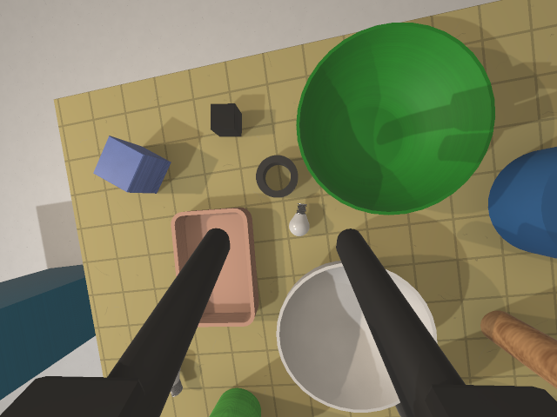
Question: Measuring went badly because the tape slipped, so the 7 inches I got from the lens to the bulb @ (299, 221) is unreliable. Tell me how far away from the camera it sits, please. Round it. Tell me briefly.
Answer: The range from the camera to the bulb @ (299, 221) is 9 inches.

